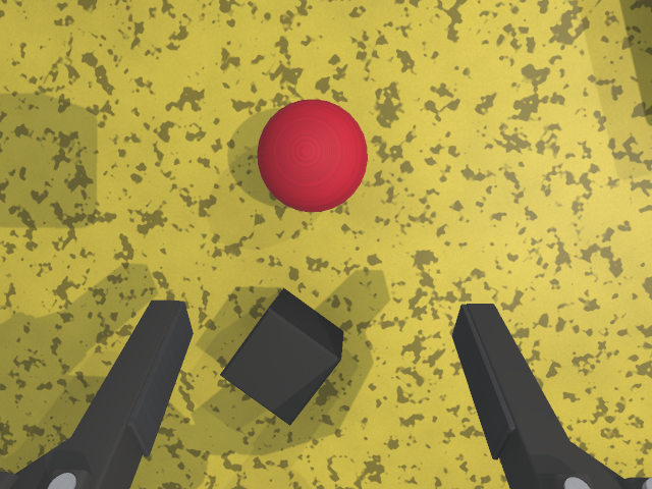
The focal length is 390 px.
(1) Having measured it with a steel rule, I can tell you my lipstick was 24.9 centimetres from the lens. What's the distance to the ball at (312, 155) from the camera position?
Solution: Approx. 12.3 centimetres.
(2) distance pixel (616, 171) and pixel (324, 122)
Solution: Approx. 11.9 centimetres.
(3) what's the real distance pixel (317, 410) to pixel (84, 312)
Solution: Approx. 11.5 centimetres.
